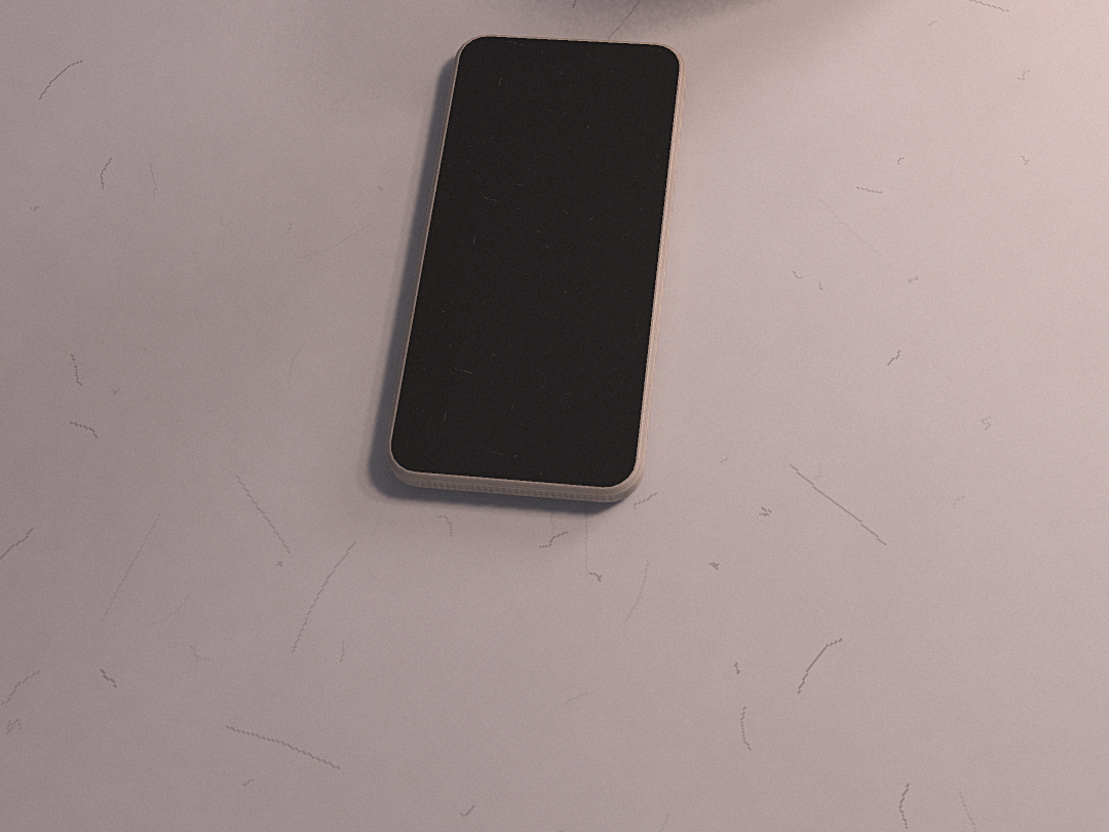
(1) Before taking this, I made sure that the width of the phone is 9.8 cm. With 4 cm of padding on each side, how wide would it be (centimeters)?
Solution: 17.8 cm
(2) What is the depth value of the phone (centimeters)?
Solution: 64.5 cm
